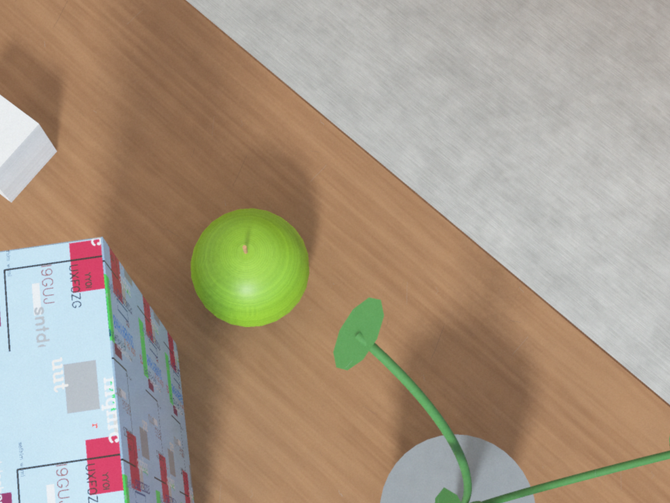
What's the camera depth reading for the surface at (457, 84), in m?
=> 1.603
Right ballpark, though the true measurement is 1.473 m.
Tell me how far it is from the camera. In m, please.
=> 1.473
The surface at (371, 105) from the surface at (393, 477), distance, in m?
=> 0.941
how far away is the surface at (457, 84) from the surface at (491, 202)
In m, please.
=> 0.173
